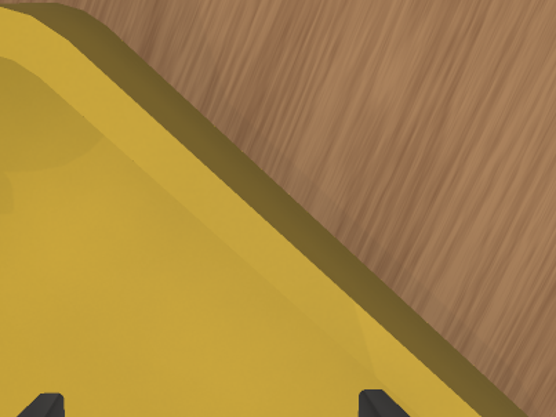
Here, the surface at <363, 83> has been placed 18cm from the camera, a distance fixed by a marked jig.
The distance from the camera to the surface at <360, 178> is 19cm.
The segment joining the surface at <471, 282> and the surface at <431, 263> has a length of 1cm.
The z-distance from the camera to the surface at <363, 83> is 18cm.
